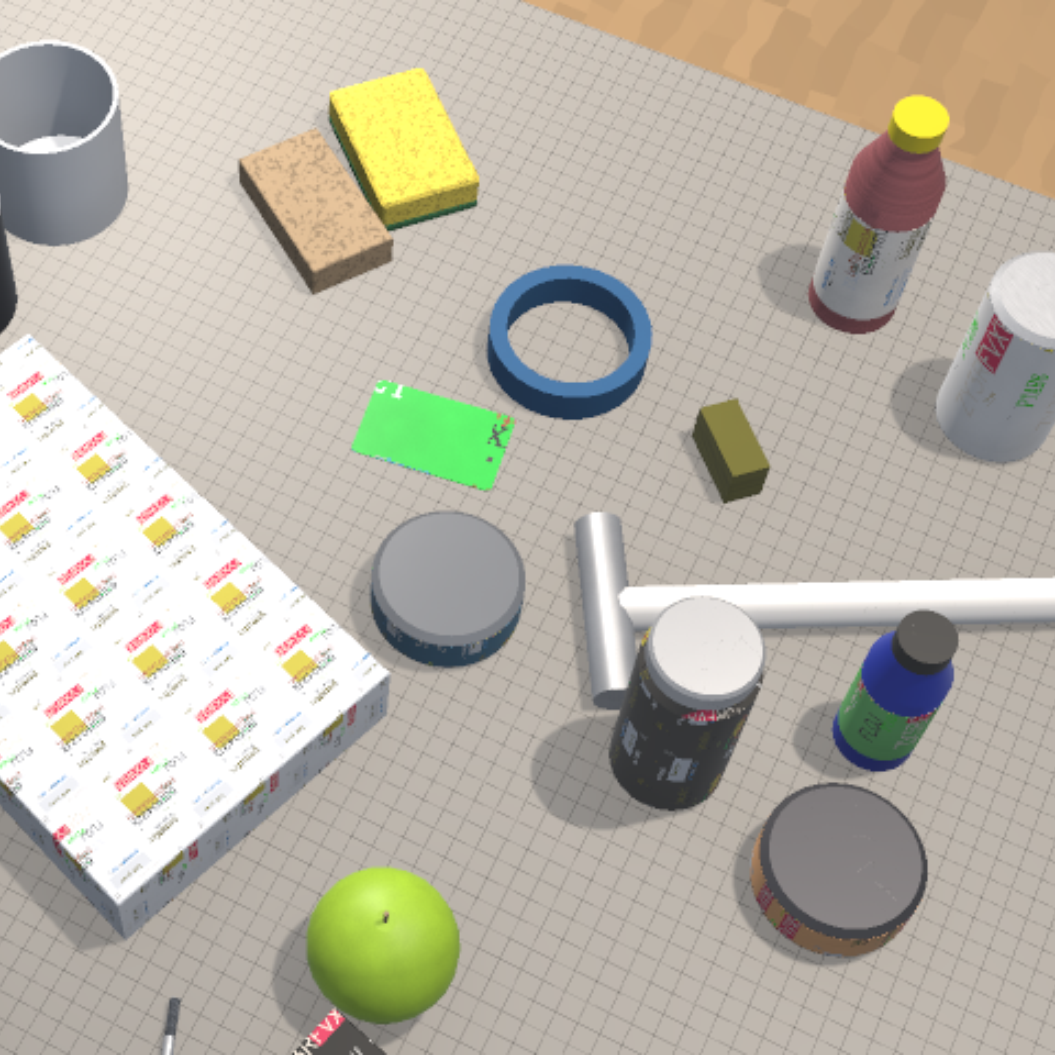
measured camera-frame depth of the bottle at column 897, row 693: 107 cm.
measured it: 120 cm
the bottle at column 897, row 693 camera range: 120 cm.
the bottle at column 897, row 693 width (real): 4.8 cm.
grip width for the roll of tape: 10.6 cm.
